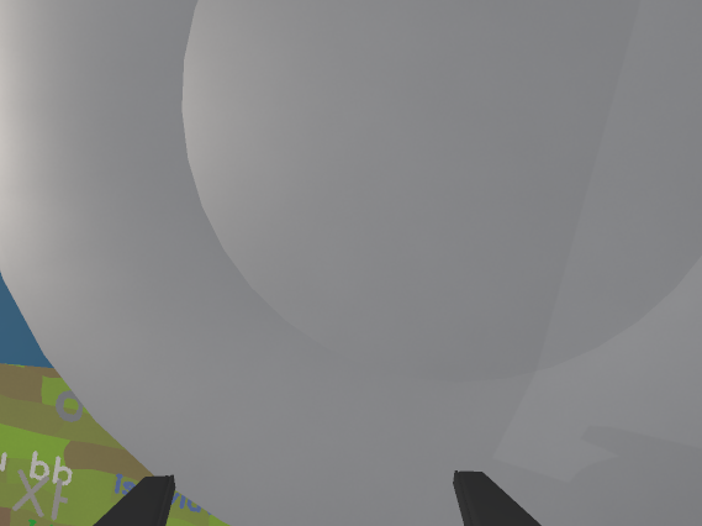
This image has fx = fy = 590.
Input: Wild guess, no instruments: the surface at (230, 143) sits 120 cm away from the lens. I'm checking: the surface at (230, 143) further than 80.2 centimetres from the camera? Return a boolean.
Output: false
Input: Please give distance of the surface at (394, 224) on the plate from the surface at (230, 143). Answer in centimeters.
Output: 5 centimetres
